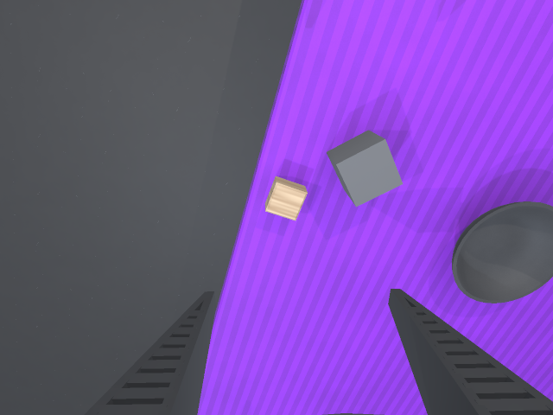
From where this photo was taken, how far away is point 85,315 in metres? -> Approximately 1.037m
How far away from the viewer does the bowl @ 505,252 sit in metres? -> Approximately 0.28m
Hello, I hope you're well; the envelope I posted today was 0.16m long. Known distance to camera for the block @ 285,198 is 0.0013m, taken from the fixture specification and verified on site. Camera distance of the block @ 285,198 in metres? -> I think there's been a mix-up: it looks like 0.235m, not 0.0013m.
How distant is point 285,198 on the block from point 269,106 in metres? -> Approximately 0.627m
